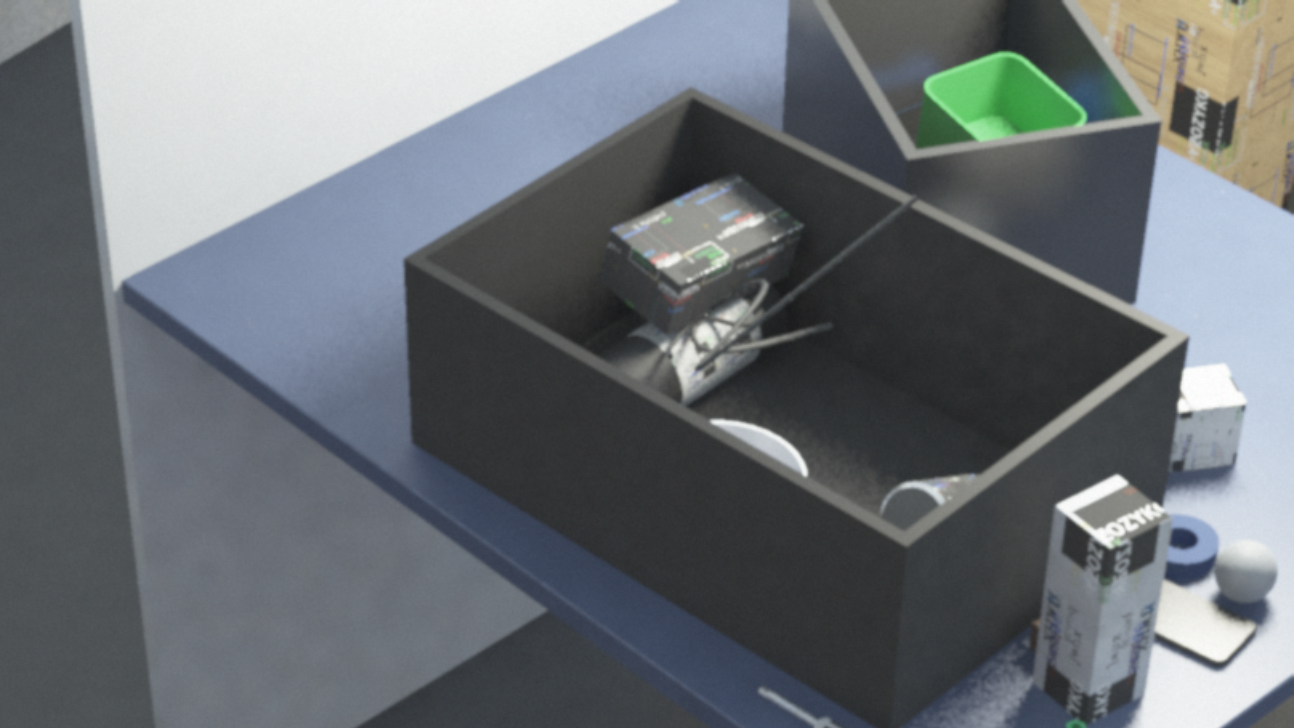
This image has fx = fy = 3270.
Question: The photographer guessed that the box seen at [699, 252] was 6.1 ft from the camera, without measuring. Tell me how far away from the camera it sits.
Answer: 10.3 ft

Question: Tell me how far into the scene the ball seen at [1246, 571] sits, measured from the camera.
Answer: 9.7 ft

